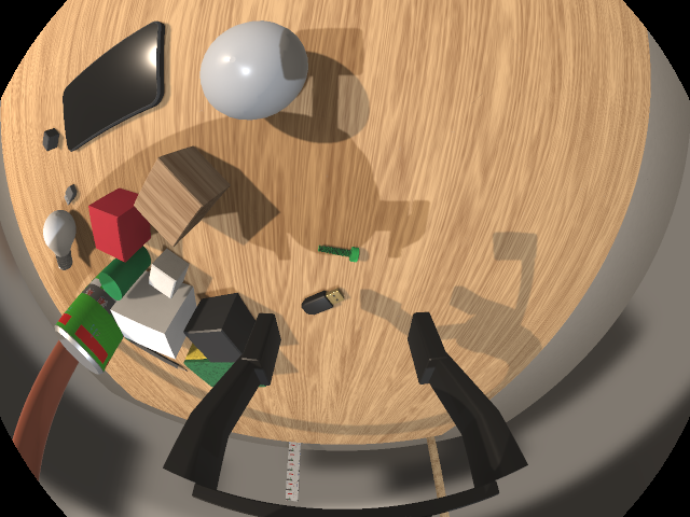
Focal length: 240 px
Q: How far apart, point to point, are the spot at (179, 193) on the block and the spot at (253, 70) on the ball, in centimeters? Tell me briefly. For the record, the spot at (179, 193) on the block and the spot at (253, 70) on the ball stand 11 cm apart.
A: From what you told me, 11 cm.
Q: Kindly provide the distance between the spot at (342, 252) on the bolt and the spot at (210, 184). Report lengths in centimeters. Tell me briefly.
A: It comes to 14.5 cm.
